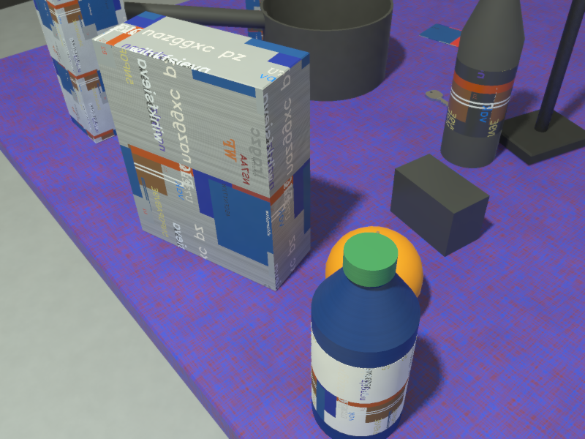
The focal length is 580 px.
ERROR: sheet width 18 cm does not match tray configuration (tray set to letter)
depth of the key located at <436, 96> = 74 cm.
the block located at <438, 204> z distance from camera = 51.2 cm.
